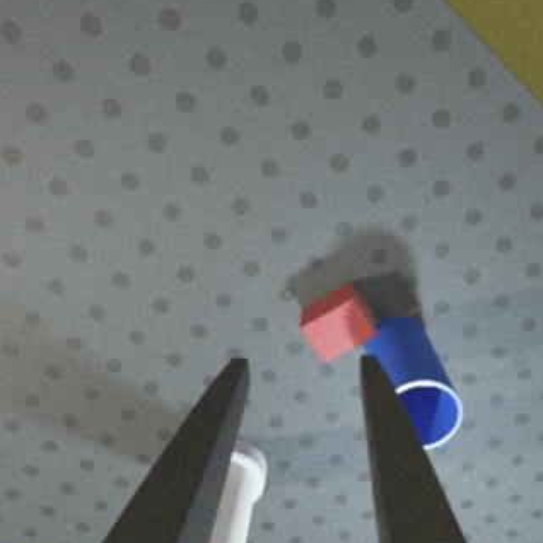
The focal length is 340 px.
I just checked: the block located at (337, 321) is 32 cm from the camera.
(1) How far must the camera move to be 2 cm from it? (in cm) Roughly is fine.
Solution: 30 cm
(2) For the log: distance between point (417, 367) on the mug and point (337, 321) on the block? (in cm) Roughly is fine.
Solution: 8 cm
